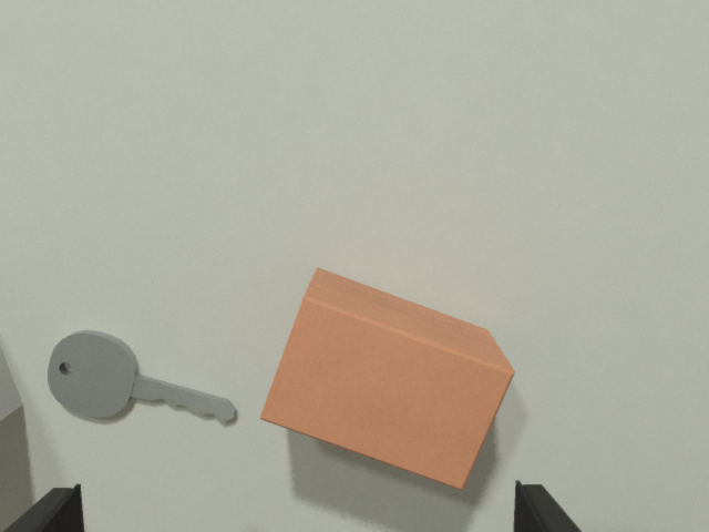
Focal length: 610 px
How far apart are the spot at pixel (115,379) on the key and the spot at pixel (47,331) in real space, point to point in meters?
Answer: 0.026 m
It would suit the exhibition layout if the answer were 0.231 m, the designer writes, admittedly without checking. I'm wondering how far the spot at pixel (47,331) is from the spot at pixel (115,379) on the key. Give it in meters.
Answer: 0.026 m
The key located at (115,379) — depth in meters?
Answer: 0.186 m
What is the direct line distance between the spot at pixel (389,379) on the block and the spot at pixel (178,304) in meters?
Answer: 0.073 m
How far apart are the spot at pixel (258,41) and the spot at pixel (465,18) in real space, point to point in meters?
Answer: 0.057 m
